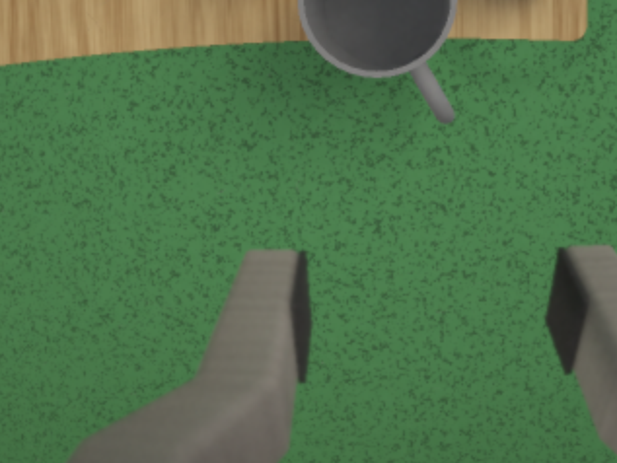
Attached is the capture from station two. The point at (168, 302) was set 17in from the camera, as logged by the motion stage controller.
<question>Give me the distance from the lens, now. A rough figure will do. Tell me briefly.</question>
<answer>That's 17in.</answer>
